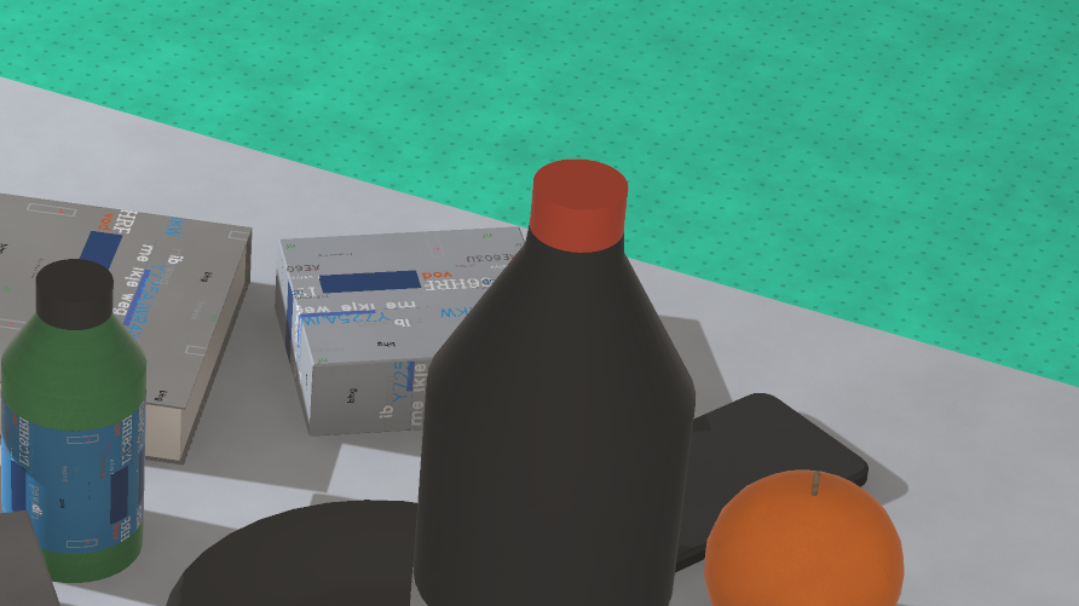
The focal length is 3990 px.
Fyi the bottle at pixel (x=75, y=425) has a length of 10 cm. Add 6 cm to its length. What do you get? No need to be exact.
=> 16 cm.
